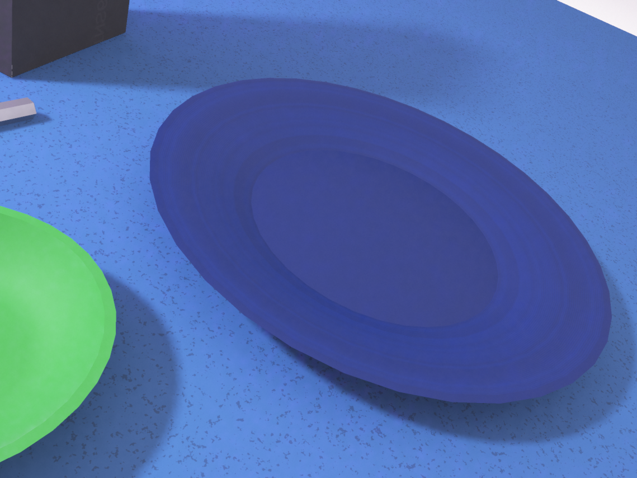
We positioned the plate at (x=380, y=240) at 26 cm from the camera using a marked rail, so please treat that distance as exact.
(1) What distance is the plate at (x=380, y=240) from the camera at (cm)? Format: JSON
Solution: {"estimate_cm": 26}
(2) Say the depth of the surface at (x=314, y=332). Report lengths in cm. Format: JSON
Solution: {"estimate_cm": 19.3}
